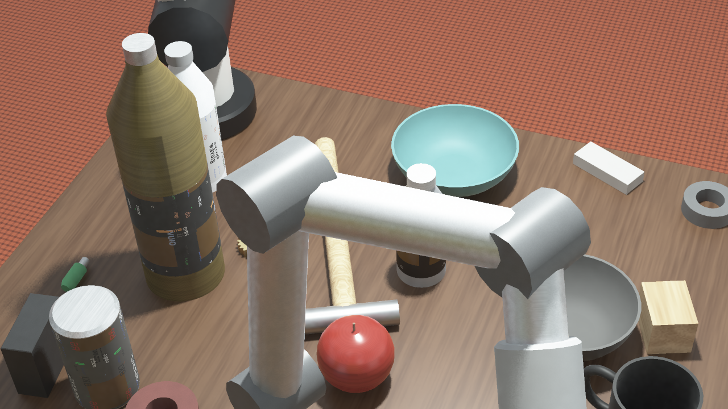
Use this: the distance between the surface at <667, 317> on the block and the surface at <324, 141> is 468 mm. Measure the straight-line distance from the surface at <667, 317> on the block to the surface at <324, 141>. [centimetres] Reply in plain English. The segment joining the surface at <667, 317> on the block and the surface at <324, 141> has a length of 46.8 centimetres.
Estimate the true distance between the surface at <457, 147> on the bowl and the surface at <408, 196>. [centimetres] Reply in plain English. Measured in 3D, the distance from the surface at <457, 147> on the bowl to the surface at <408, 196> is 60.7 centimetres.
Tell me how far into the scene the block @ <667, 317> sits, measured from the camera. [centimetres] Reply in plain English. The block @ <667, 317> has a depth from the camera of 115.7 centimetres.
